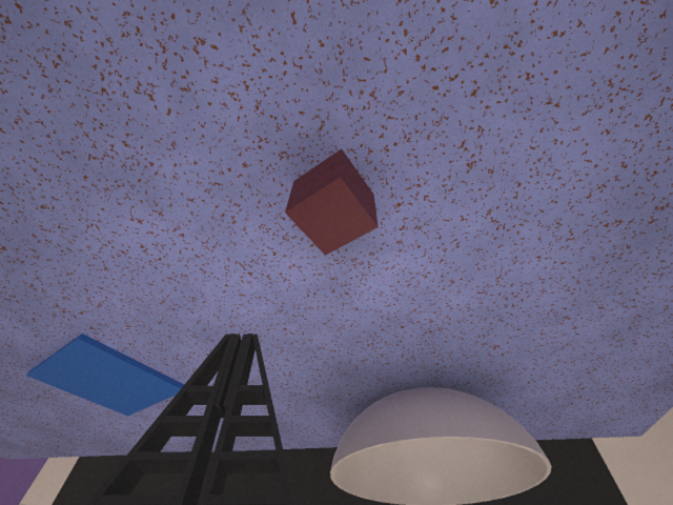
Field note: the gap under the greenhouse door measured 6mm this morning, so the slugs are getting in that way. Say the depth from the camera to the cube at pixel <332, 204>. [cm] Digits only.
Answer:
14.4
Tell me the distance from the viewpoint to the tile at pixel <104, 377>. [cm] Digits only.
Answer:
30.5
